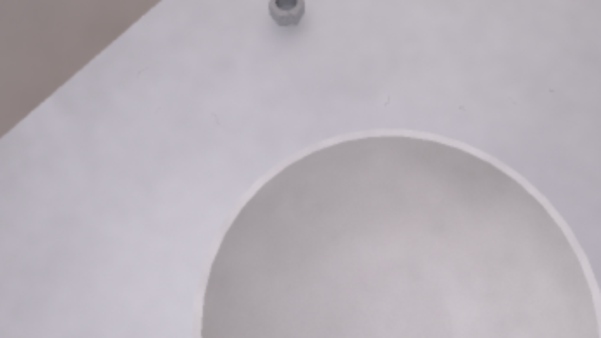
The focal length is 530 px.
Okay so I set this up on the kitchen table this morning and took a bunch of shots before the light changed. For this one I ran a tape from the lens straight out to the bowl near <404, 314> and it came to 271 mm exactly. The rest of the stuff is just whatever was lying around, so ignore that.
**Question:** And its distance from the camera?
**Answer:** 271 mm

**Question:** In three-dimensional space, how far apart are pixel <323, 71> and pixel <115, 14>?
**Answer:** approximately 699 mm

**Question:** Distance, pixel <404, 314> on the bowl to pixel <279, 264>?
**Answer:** approximately 70 mm

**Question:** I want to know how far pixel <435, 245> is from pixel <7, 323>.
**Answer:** approximately 230 mm

